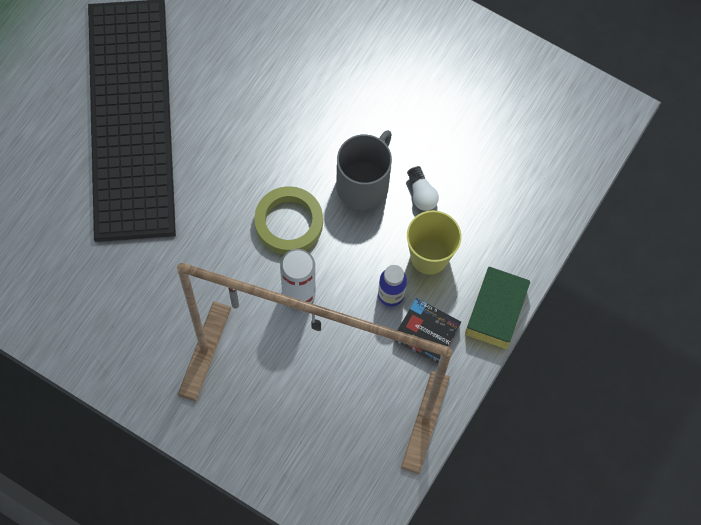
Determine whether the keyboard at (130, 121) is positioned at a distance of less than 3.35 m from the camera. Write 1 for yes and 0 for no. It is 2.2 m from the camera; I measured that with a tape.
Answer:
1
